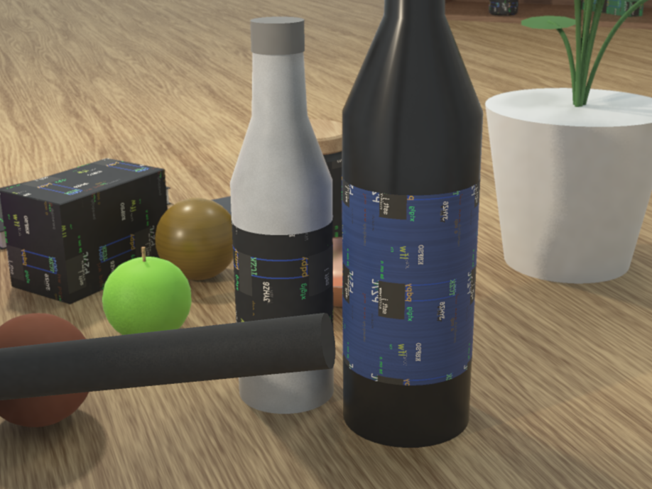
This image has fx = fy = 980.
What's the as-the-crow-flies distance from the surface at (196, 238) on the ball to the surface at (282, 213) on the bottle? I get 223 millimeters.
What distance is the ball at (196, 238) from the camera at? Estimated at 760 millimeters.
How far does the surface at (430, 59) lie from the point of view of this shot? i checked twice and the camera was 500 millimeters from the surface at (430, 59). From what you told me, 500 millimeters.
